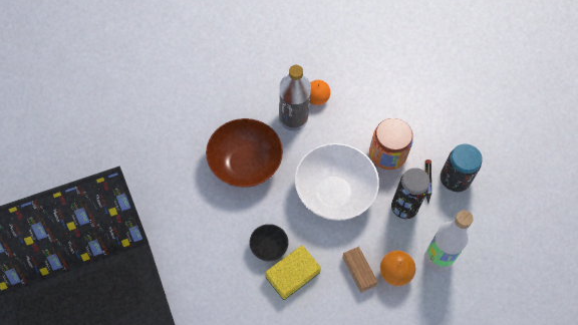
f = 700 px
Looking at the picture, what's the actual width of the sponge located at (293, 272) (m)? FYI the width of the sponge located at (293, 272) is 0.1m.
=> 0.1m
